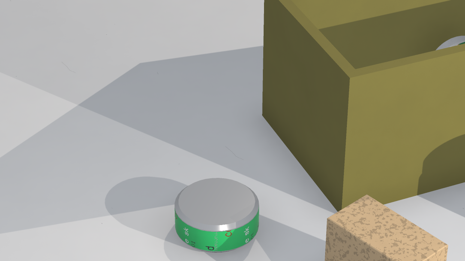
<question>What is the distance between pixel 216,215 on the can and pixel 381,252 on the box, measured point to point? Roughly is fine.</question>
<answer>Just about 19 centimetres.</answer>
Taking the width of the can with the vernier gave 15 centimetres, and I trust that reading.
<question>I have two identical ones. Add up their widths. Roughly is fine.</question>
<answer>That would be 30 centimetres.</answer>
